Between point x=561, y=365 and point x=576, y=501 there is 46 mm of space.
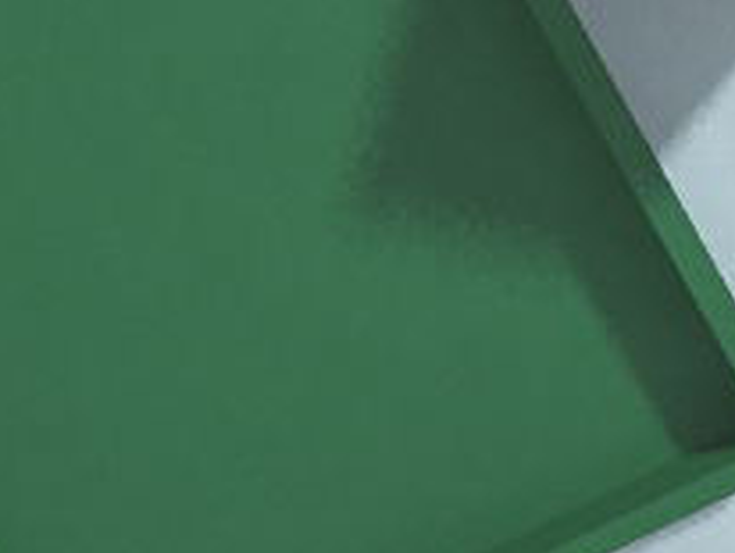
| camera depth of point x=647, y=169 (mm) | 338 |
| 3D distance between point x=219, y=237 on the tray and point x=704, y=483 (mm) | 157 |
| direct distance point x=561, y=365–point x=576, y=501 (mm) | 46 |
